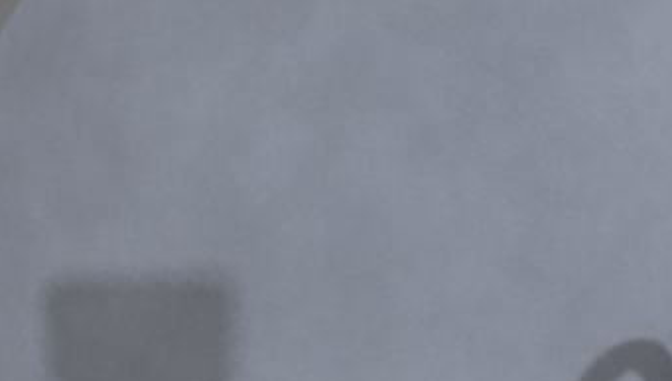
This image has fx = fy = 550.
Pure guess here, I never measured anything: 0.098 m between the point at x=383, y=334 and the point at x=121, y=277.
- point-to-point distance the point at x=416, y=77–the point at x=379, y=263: 0.055 m
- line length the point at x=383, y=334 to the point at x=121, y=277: 0.095 m
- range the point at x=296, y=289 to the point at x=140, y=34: 0.099 m
